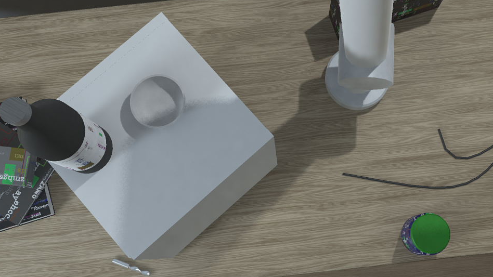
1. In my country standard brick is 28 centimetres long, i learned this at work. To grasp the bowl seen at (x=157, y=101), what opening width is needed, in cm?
The bowl seen at (x=157, y=101): about 8.3 cm.
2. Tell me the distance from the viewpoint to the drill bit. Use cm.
Maybe 139.9 cm.
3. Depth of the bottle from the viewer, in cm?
I'd say 87.4 cm.
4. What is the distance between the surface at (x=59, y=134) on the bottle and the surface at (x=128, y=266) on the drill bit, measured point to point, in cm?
Around 59.3 cm, point to point.
